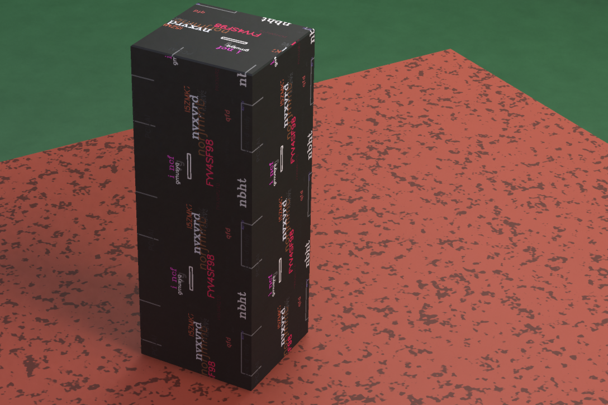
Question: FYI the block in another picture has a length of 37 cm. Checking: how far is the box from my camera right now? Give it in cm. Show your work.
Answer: Real size ≈ 21.0 cm
Edge pixels: (214, 378), (223, 7)
Size in pixels = √((223 - 214)² + (378 - 7)²) = 371 px
Focal length ≈ 1640 px
Distance from the camera = focal length × real size / size in pixels = 1640 × 21.0 / 371 = 92.8 cm
